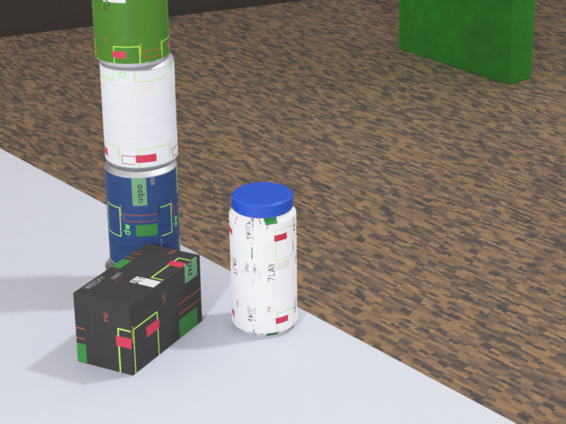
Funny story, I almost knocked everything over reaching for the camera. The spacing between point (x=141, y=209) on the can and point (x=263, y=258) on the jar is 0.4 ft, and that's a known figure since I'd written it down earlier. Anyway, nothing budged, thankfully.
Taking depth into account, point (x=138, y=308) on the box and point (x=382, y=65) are 9 ft apart.
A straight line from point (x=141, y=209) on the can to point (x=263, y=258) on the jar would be 0.4 ft long.
